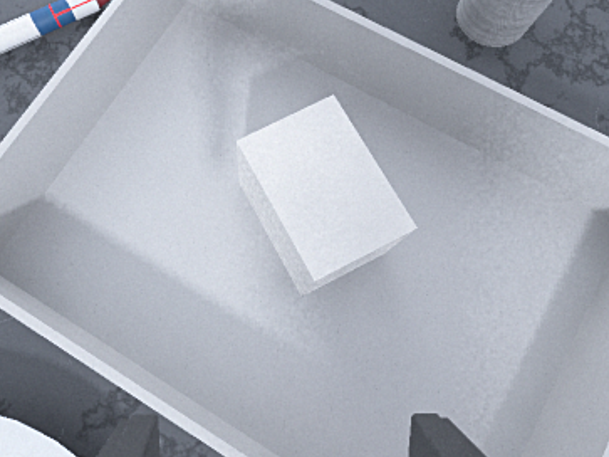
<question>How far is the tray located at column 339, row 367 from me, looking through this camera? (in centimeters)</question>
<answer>20.7 centimetres</answer>
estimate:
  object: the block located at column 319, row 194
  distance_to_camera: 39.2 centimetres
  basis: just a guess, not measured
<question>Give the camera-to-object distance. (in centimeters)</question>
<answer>18.3 centimetres</answer>
